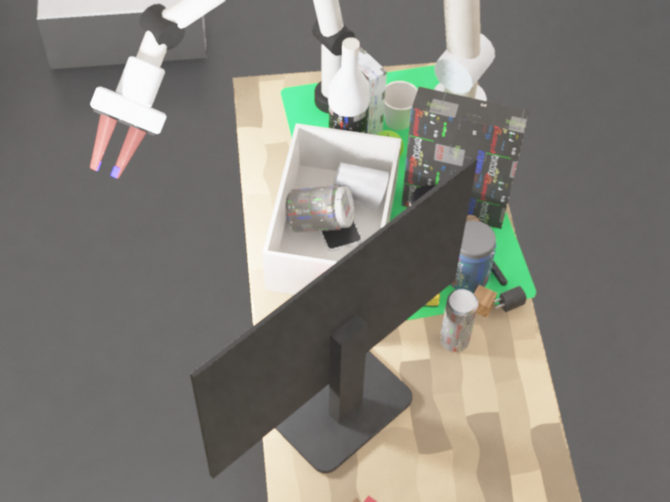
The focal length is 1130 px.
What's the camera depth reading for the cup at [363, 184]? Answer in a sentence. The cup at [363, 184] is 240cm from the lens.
The distance between the lens and the cup at [363, 184] is 240cm.
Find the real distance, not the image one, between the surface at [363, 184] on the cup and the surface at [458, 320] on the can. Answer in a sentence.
Going straight from the surface at [363, 184] on the cup to the surface at [458, 320] on the can covers 40cm.
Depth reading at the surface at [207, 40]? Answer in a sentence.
The distance between the lens and the surface at [207, 40] is 408cm.
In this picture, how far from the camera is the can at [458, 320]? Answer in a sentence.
The can at [458, 320] sits 217cm from the camera.
